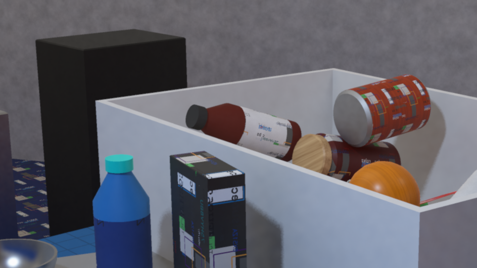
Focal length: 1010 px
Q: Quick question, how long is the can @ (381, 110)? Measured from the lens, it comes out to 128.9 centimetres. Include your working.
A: Depth = 128.9 cm (given)
Opposite edges: (335, 123), (429, 95)
Size in pixels = sqrt((429 - 335)^2 + (123 - 95)^2) = 98 px
Actual size = depth * size in pixels / focal length = 128.9 * 98 / 1010 = 12.5 cm
